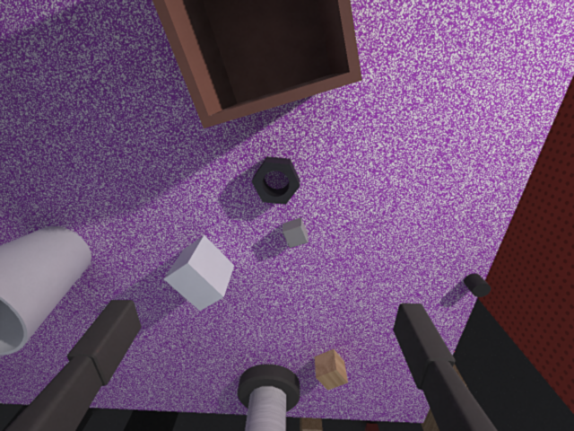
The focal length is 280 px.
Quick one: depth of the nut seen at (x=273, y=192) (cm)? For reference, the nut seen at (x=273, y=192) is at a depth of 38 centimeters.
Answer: 38 centimeters
